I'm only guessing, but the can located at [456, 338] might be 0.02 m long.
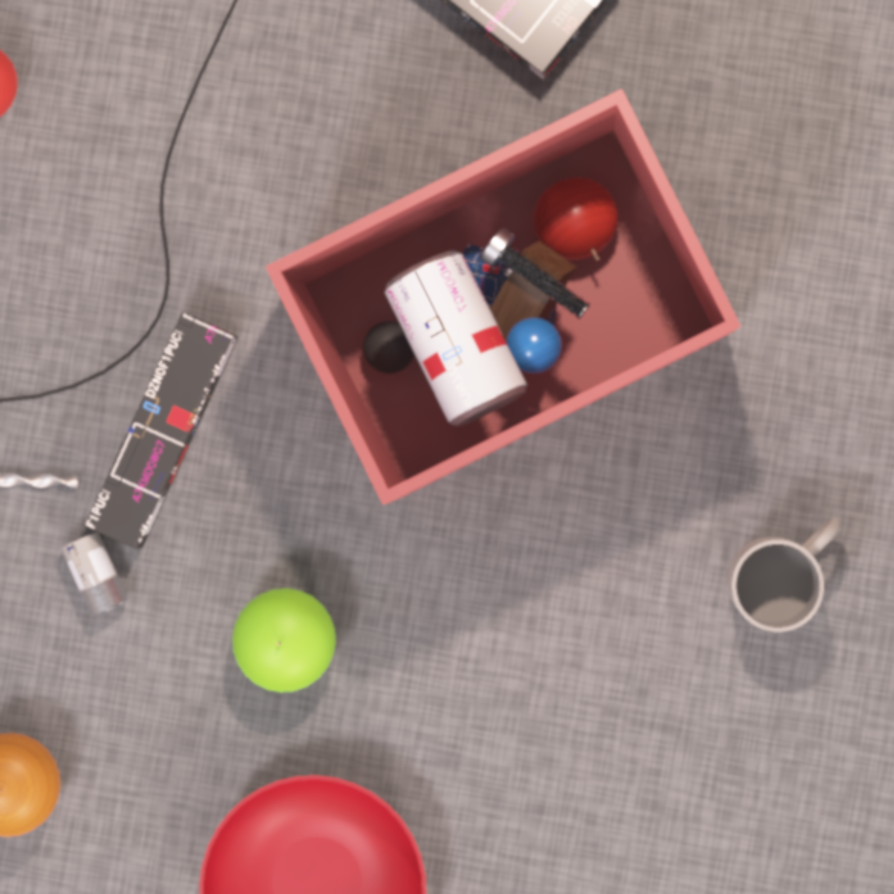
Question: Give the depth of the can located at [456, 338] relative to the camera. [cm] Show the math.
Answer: True span ~ 12.5 cm
Edges: (419, 265), (492, 411)
Span in the image = sqrt((492 - 419)**2 + (411 - 265)**2) = 163 px
Focal length ~ 3260 px
Distance = focal length * true span / span in the image = 3260 * 12.5 / 163 = 250.0 cm
